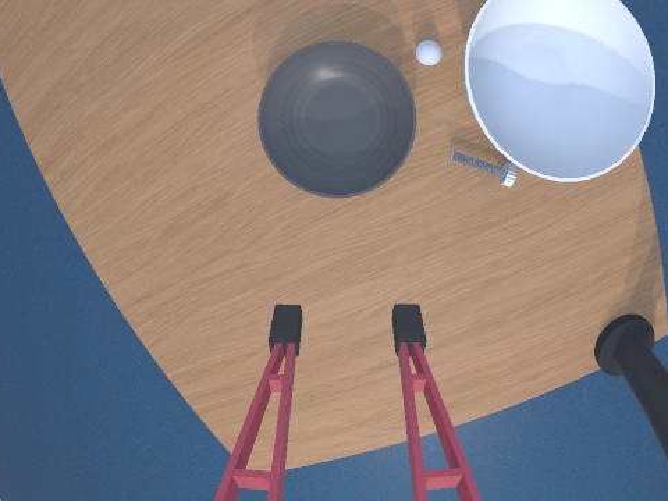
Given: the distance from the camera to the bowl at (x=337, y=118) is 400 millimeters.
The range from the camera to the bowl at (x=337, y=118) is 400 millimeters.
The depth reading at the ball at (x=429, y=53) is 346 millimeters.
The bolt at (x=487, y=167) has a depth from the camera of 385 millimeters.
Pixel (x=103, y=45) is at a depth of 401 millimeters.
